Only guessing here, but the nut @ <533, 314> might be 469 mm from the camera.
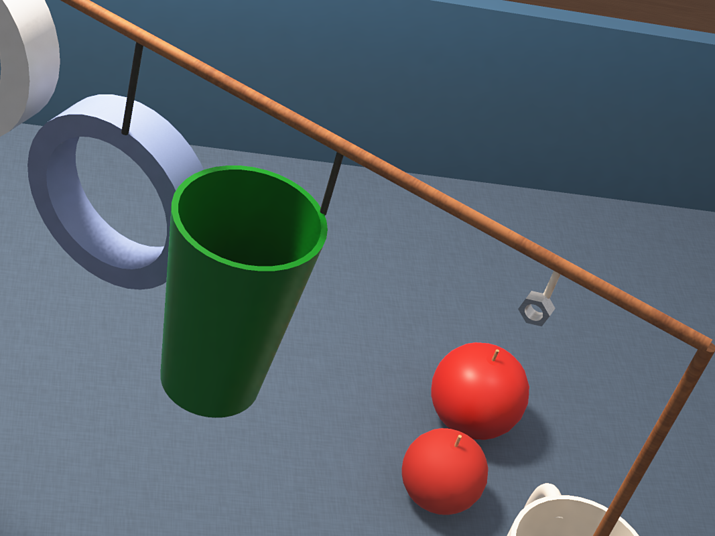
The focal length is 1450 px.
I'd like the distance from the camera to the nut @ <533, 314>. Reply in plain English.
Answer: The z-distance from the camera to the nut @ <533, 314> is 636 mm.
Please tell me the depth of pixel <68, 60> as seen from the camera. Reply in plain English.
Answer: The camera sees pixel <68, 60> at a depth of 1338 mm.
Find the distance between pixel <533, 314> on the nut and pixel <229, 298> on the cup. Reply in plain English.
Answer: Going straight from pixel <533, 314> on the nut to pixel <229, 298> on the cup covers 134 mm.
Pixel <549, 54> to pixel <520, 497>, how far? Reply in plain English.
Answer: The distance from pixel <549, 54> to pixel <520, 497> is 499 mm.
